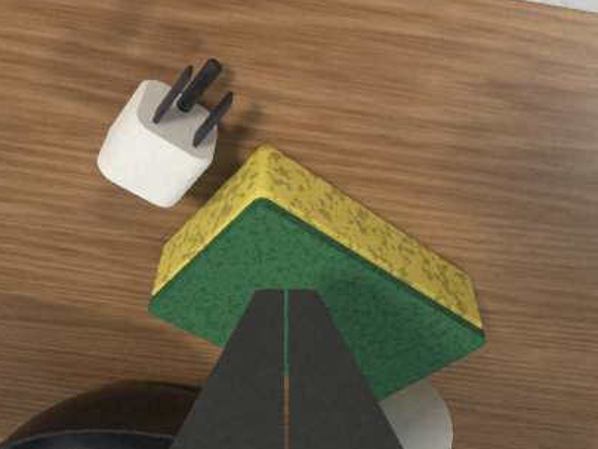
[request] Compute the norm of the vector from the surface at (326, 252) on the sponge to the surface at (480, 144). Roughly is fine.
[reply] around 6 centimetres
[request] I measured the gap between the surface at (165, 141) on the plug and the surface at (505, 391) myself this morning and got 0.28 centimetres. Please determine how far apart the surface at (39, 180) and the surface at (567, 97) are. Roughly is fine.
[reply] around 17 centimetres
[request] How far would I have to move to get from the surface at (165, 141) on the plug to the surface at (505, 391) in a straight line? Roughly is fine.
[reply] Roughly 22 centimetres. The 0.28 centimetres figure must have the wrong number or unit.
